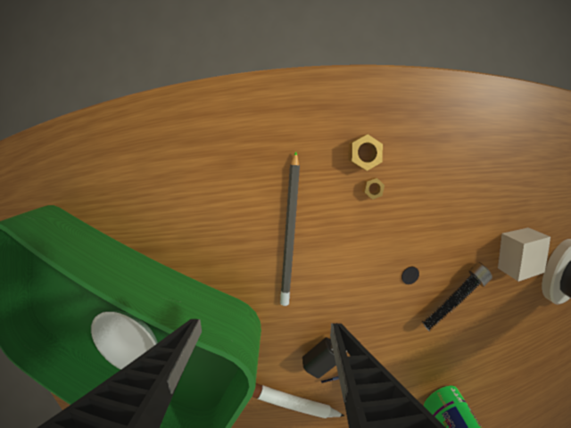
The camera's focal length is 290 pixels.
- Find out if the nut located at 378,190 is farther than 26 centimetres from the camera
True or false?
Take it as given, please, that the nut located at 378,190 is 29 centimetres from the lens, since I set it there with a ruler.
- True
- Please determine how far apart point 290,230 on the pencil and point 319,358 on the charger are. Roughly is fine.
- 15 centimetres
